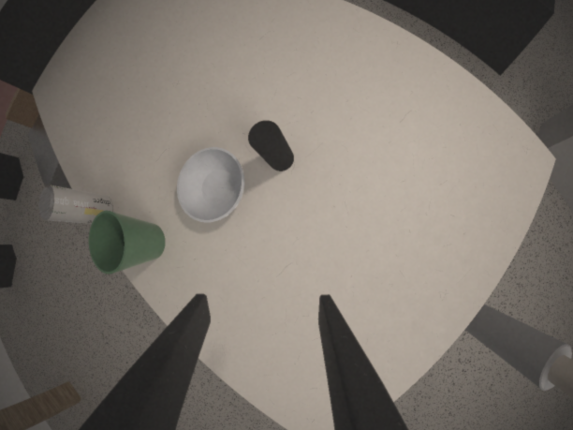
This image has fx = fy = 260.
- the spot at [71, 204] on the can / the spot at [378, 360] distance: 49.2 centimeters.
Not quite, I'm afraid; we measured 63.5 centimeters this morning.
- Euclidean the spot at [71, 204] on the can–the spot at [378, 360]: 63.5 centimeters.
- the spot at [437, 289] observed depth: 36.6 centimeters.
